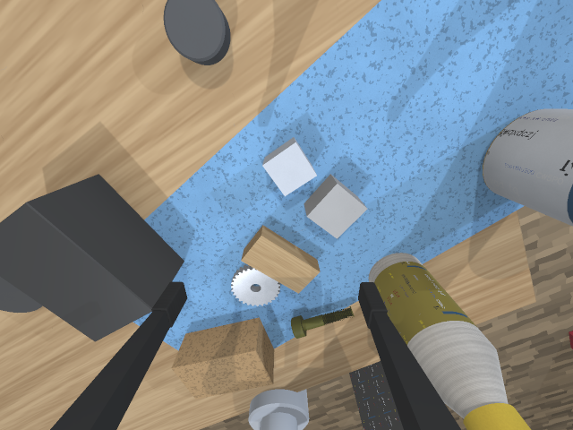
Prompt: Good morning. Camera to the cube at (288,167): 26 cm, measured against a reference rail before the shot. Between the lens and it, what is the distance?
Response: 26 cm.

